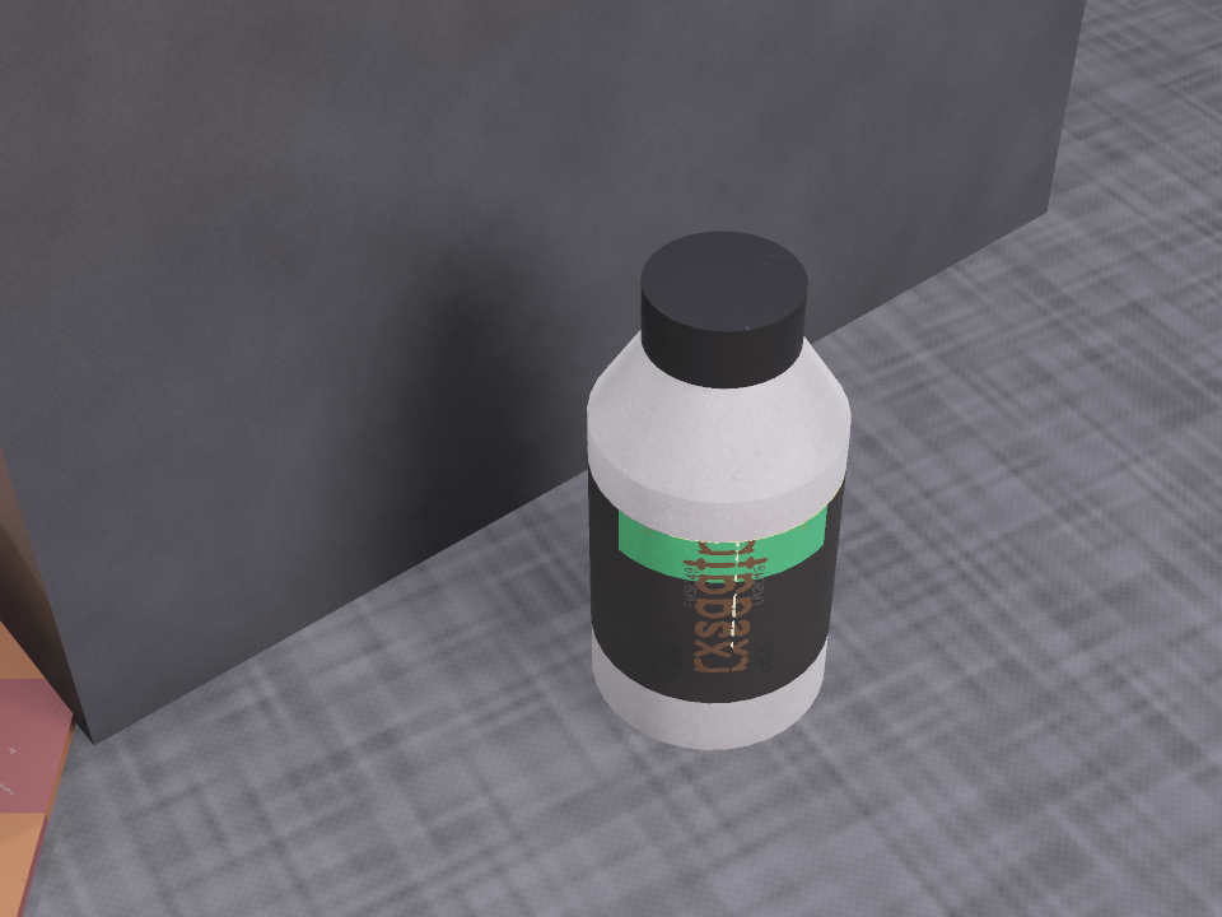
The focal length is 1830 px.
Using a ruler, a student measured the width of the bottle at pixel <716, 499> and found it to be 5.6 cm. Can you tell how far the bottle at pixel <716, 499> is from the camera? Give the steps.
Actual size ≈ 5.6 cm (as stated)
Endpoints: (588, 490), (843, 490)
Size in pixels = 843 − 588 = 255 px
Depth = focal length × actual size ÷ size in pixels = 1830 × 5.6 ÷ 255 = 40.2 cm
